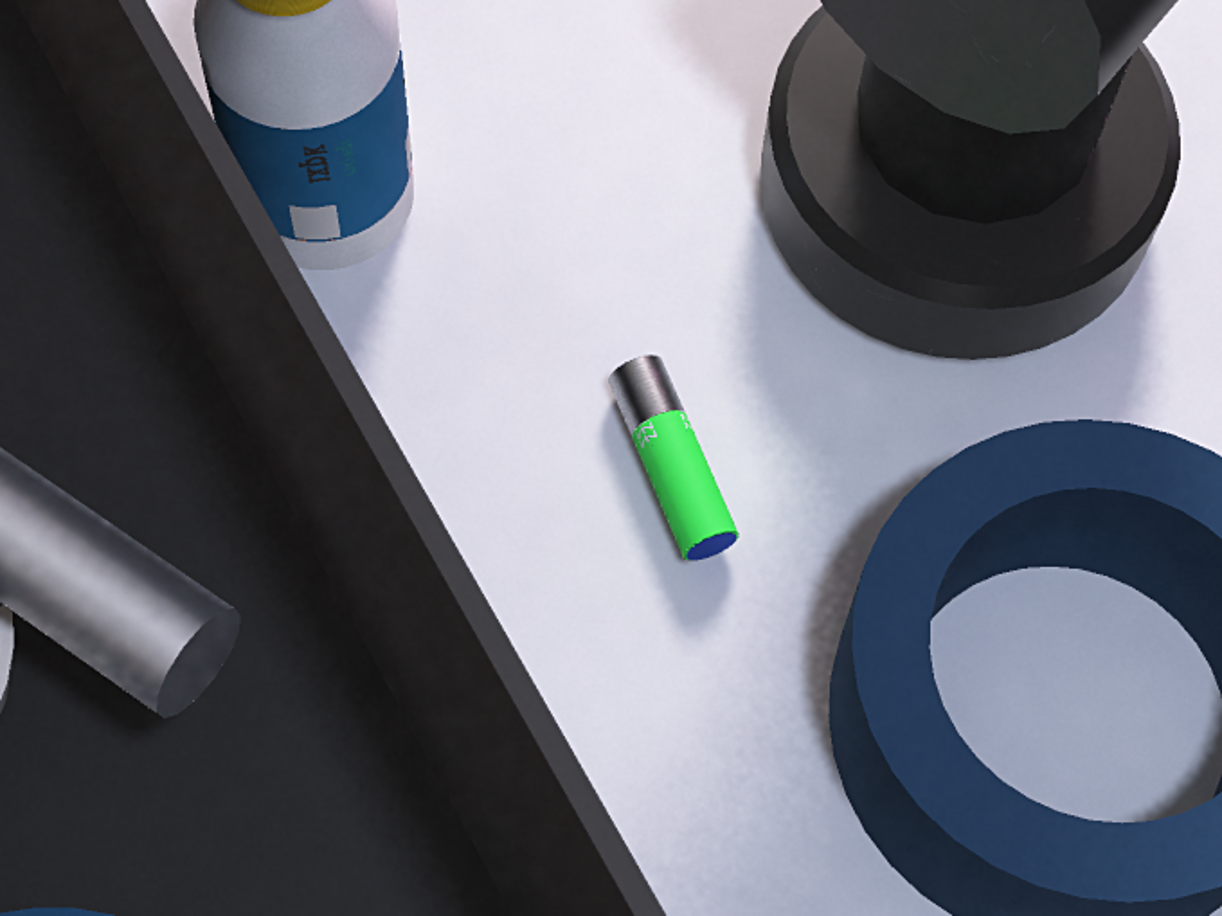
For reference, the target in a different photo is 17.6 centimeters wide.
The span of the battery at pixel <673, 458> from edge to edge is 1.4 centimeters.
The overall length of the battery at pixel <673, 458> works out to 5.2 centimeters.
